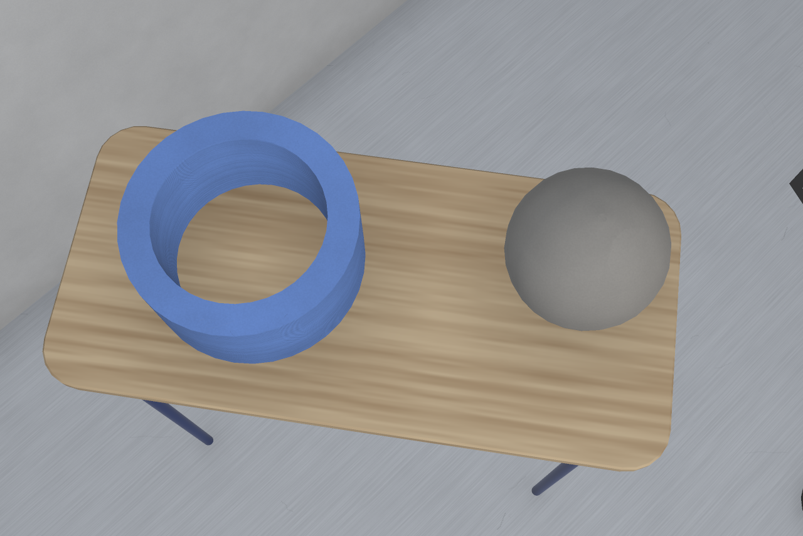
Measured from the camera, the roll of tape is 16.7 inches away.
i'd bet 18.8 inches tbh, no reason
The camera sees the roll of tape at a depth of 16.7 inches.
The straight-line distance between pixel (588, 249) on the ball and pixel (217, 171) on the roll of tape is 6.9 inches.
